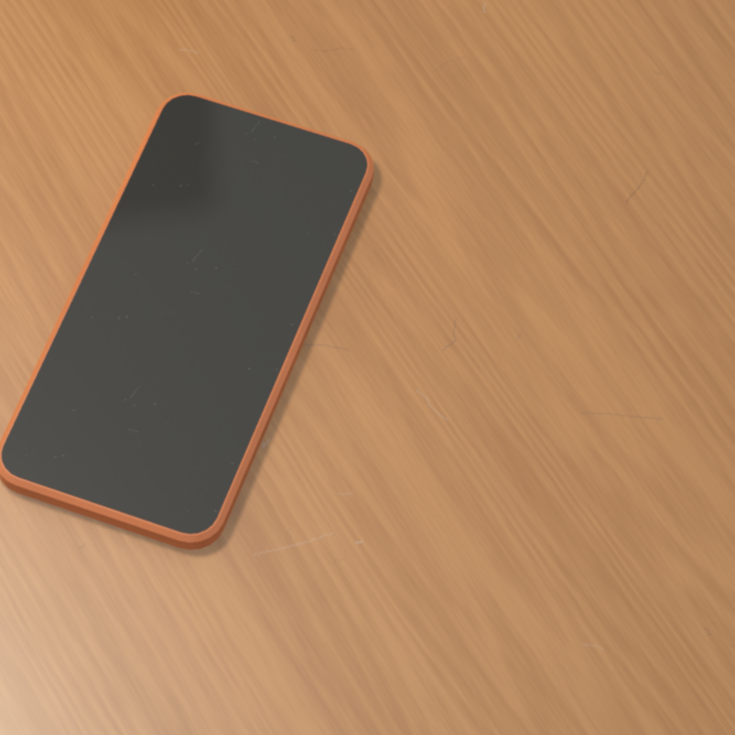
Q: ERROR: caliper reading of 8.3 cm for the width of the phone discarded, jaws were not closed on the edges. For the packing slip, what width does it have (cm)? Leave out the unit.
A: 7.5
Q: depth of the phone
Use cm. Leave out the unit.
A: 101.8
